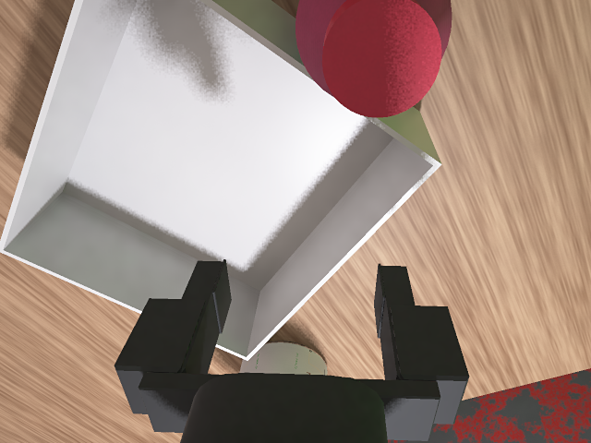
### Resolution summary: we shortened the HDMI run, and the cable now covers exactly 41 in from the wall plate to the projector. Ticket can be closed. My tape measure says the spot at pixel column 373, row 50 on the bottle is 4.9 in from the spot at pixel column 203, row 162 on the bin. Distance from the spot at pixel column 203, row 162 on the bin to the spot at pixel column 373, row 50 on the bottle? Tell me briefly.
That's given as 4.9 in.

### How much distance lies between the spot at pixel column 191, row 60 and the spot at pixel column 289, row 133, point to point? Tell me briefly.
It comes to 1.8 in.

